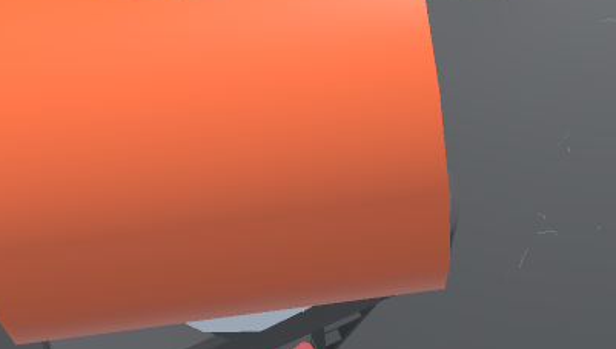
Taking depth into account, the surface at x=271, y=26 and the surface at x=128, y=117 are 1.3 inches apart.
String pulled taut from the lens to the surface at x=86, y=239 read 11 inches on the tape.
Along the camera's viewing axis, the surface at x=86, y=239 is 11 inches out.
